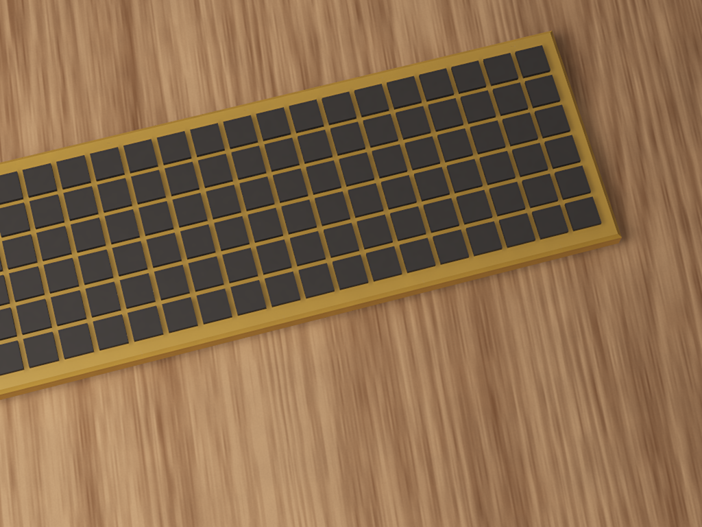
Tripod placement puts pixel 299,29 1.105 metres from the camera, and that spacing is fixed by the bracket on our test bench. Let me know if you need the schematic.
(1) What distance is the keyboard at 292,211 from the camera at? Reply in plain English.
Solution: The camera sees the keyboard at 292,211 at a depth of 1.044 metres.
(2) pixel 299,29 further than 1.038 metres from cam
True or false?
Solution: True
